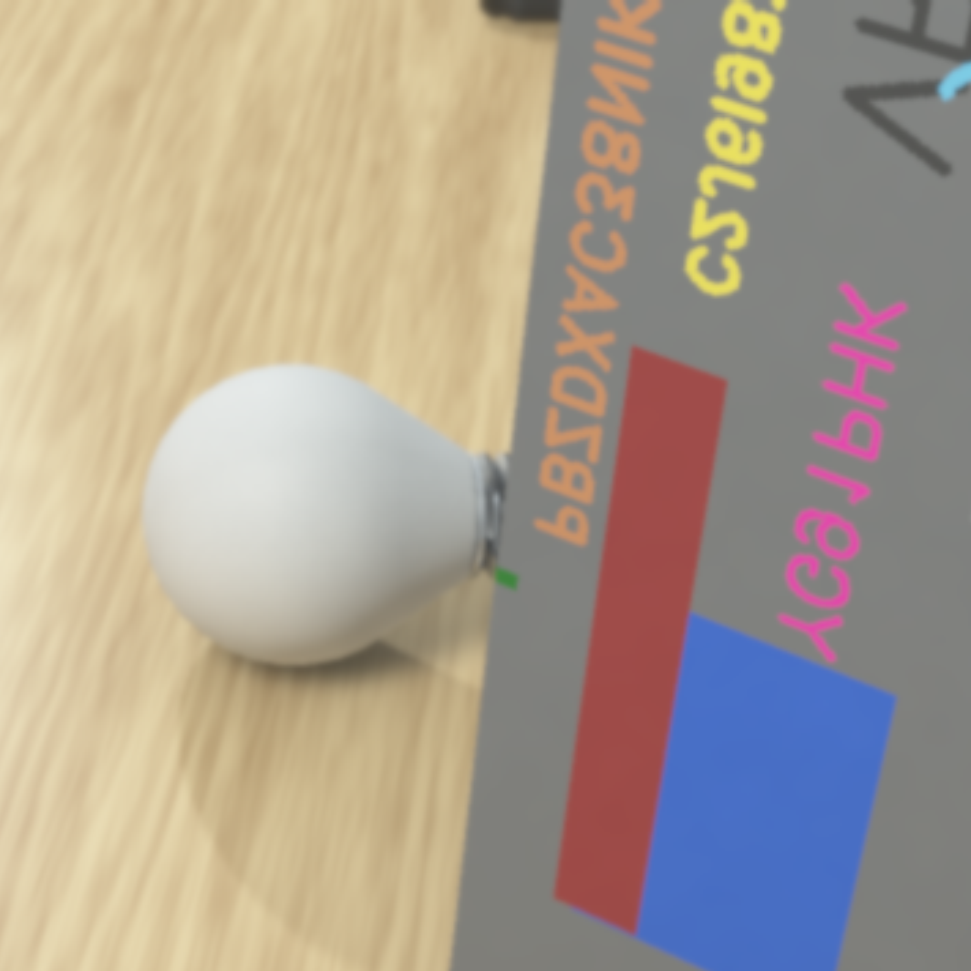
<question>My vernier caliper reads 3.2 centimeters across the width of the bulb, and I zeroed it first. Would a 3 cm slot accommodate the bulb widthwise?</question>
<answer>No.</answer>
